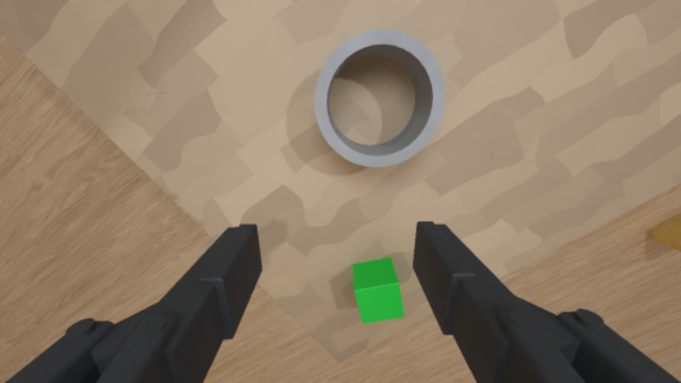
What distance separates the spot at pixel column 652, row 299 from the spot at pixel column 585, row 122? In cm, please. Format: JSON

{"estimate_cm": 153.6}

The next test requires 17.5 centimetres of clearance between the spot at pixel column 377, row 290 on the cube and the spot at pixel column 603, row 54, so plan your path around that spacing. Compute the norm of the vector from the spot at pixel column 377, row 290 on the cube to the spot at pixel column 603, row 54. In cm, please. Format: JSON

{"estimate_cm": 28.2}

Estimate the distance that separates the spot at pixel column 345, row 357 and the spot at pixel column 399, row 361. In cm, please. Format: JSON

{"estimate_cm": 113.5}

